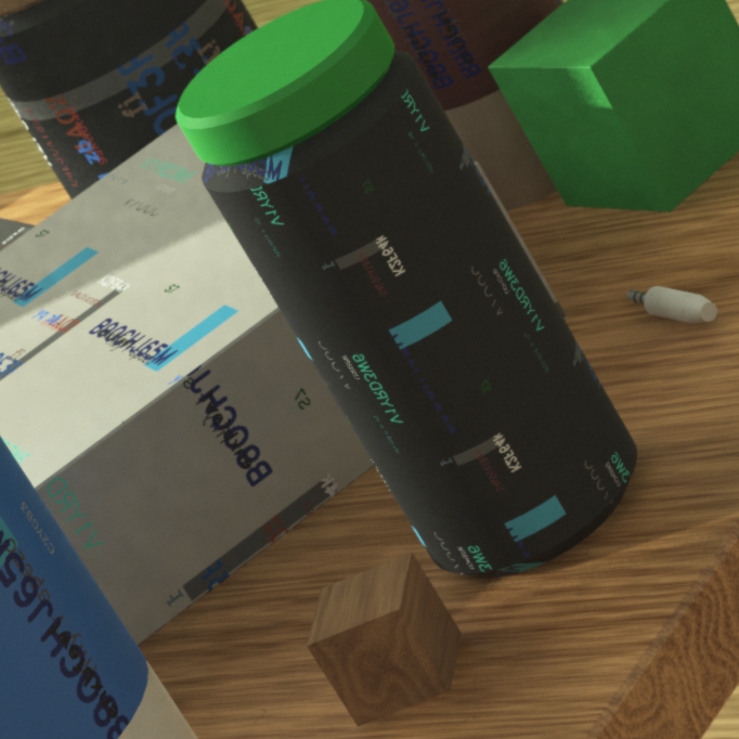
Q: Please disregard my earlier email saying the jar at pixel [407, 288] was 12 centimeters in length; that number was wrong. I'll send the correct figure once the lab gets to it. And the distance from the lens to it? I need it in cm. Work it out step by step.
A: Actual size: about 16.0 cm
Edge pixels: (256, 29), (558, 555)
Size in pixels = sqrt((558 - 256)^2 + (555 - 29)^2) = 607 px
Focal length: about 3780 px
Distance from the camera = focal length * actual size / size in pixels = 3780 * 16.0 / 607 = 99.6 cm
